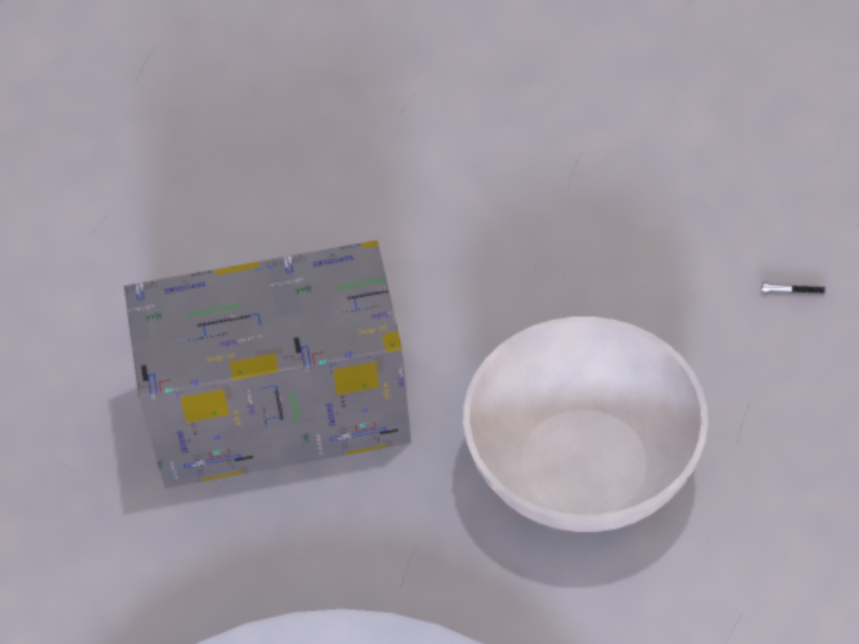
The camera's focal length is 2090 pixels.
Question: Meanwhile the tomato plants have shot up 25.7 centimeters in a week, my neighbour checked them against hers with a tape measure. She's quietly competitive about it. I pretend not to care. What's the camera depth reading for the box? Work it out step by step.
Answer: Real size ~ 11.8 cm
Endpoints: (138, 388), (400, 339)
Apparent size = sqrt((400 - 138)**2 + (388 - 339)**2) = 267 px
Distance = focal length * real size / apparent size = 2090 * 11.8 / 267 = 92.4 cm
